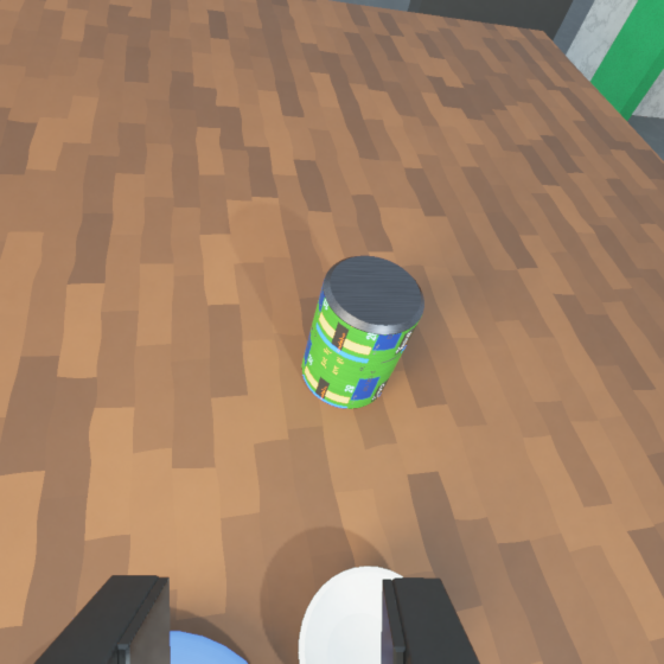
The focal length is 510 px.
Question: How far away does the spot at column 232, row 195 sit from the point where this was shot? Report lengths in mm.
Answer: 561 mm

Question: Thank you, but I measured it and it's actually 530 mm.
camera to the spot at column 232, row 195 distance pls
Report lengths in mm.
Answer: 530 mm

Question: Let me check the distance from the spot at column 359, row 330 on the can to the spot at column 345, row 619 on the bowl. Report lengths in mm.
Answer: 175 mm

